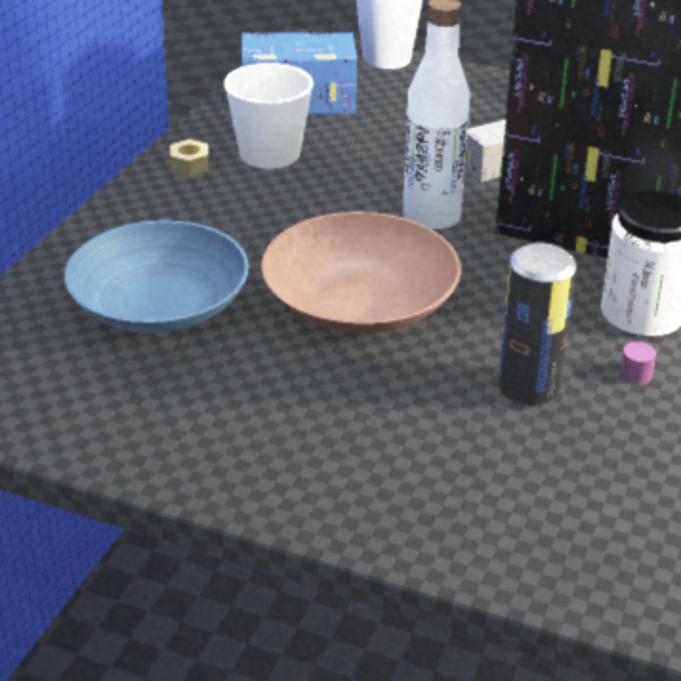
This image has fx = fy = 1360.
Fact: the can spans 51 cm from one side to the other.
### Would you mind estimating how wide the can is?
It looks closer to 51 mm, so I'd double-check that 51 cm.

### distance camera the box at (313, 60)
approx. 1524 mm

